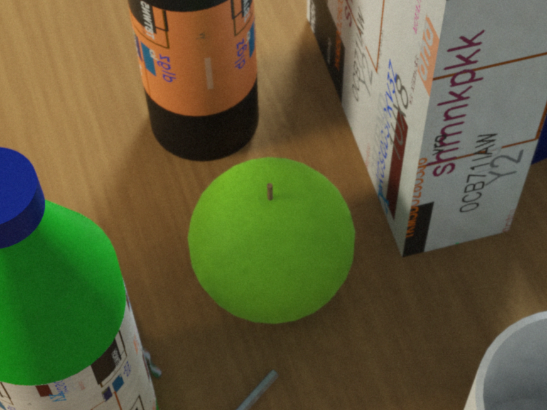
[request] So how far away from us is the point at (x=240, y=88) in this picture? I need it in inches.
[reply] about 21.1 in
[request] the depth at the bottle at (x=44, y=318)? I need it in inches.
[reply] about 14 in
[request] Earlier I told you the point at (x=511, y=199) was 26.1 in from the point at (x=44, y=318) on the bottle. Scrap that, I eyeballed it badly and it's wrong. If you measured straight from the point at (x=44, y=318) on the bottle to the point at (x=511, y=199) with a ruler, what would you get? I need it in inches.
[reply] about 10.1 in
